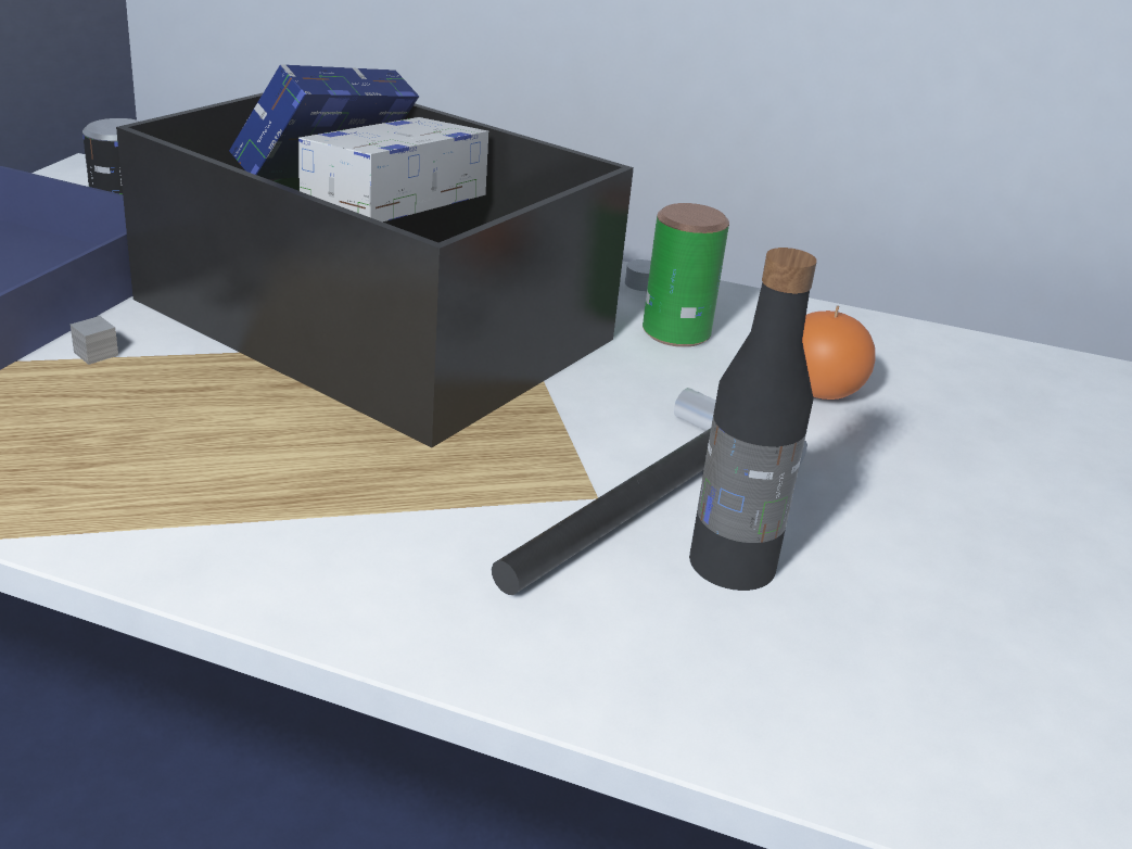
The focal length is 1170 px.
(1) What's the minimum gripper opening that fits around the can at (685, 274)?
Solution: Somewhere near 64 millimeters.
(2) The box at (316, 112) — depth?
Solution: 1033 millimeters from the camera.
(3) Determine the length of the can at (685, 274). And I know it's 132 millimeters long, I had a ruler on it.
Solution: No need to estimate: it's 132 millimeters.
